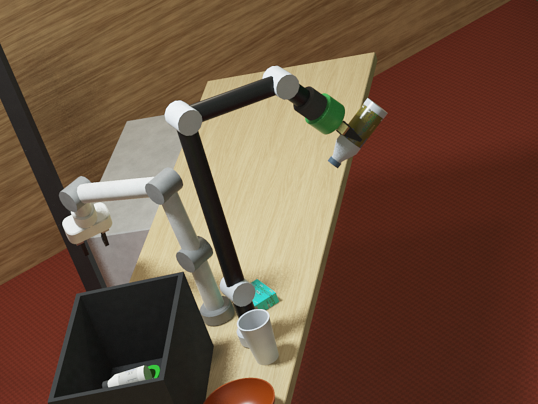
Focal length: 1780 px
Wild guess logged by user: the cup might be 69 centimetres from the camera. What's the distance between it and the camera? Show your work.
Actual span ≈ 6.4 cm
Edge pixels: (245, 341), (273, 334)
Span in the image = √((273 - 245)² + (341 - 334)²) = 29 px
Depth = focal length · actual span / span in the image = 1780 · 6.4 / 29 = 392.8 cm
